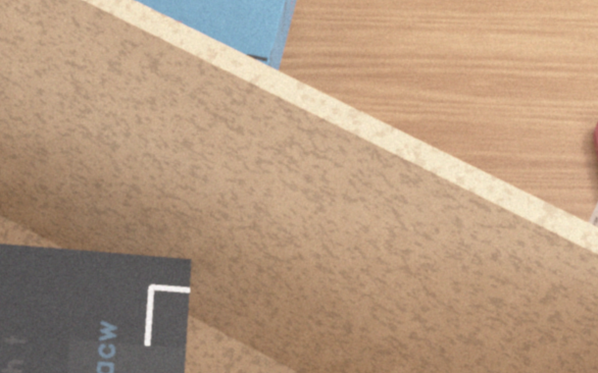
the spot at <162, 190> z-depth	650 mm
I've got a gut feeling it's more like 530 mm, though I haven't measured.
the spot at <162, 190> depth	650 mm
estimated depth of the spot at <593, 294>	547 mm
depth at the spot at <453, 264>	579 mm
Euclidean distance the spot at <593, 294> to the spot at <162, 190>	184 mm
